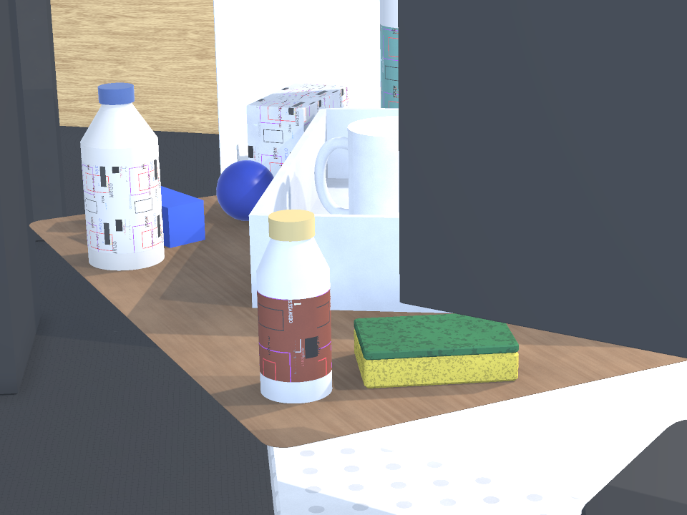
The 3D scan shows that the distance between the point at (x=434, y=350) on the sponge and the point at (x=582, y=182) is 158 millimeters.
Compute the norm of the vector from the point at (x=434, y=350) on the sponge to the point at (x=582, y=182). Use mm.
158

